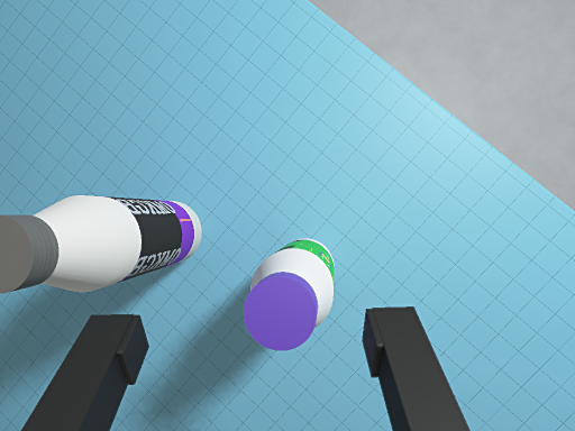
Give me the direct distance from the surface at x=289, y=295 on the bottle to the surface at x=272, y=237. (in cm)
13

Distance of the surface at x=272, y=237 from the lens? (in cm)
27.6

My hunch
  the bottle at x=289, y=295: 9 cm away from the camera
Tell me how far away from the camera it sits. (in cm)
14.7

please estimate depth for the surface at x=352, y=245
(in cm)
26.8

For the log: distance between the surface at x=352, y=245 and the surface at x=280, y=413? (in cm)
13.9

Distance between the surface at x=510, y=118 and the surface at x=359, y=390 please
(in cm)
92.3

